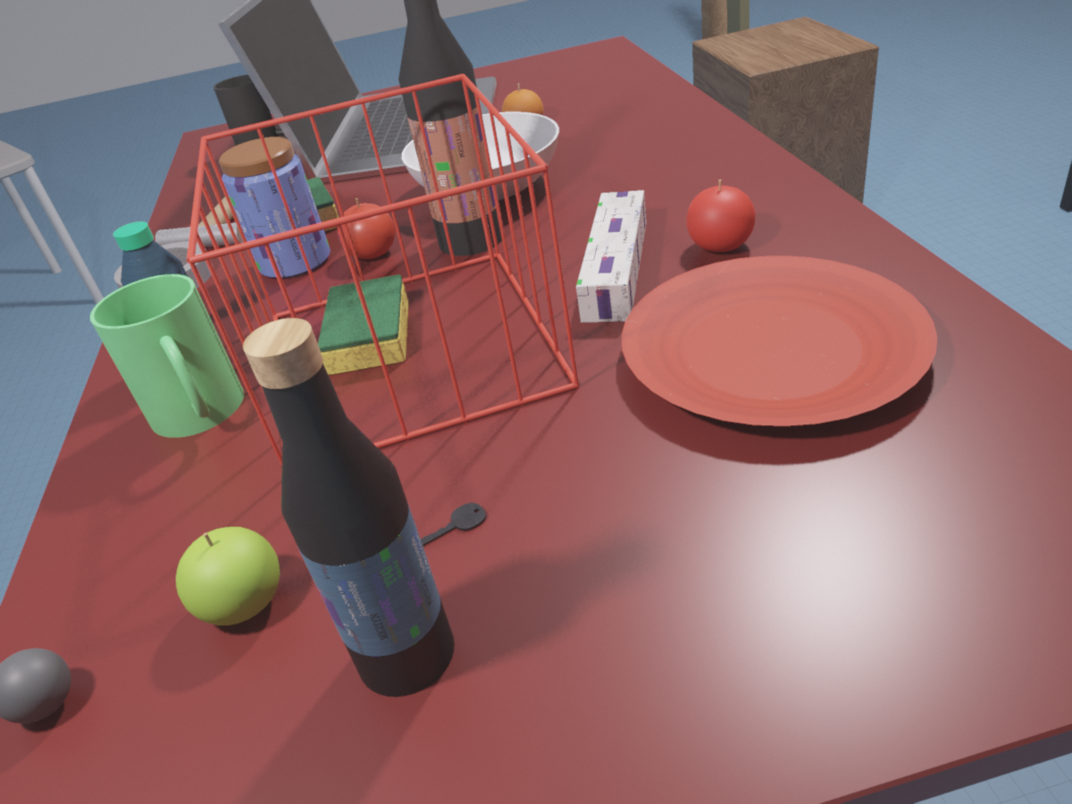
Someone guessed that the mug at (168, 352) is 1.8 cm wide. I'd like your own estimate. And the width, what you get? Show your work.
Depth ≈ 68.4 cm
Edges: (124, 378), (216, 332)
Size in the image = √((216 - 124)² + (378 - 332)²) = 103 px
Focal length ≈ 820 px
Actual size = depth × size in the image / focal length = 68.4 × 103 / 820 = 8.6 cm
